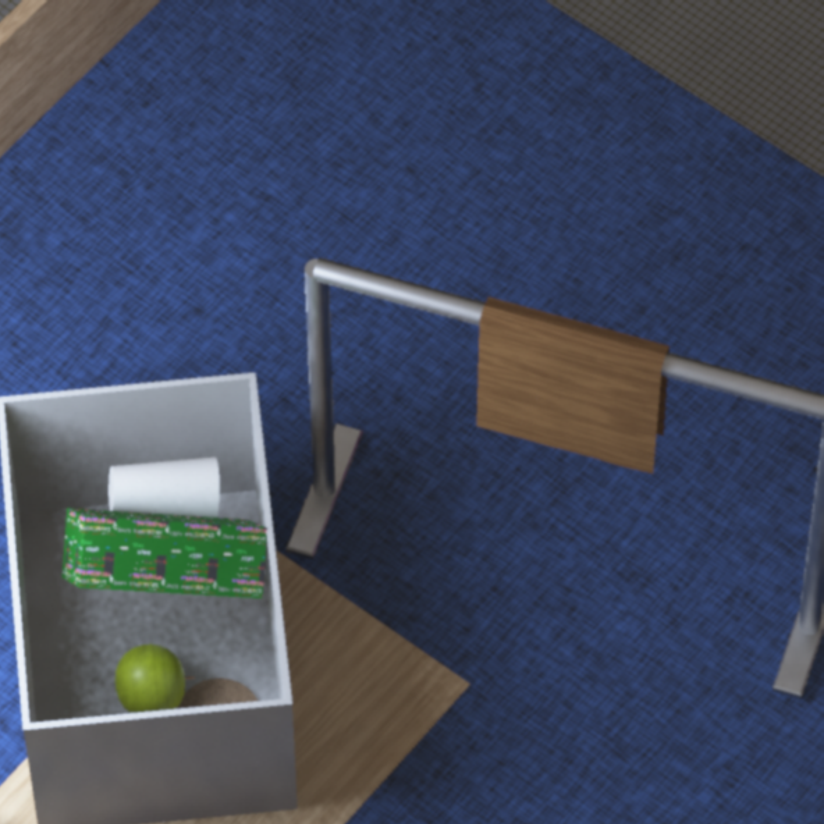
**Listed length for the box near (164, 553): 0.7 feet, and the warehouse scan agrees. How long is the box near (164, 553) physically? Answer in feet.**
It's 0.7 feet.

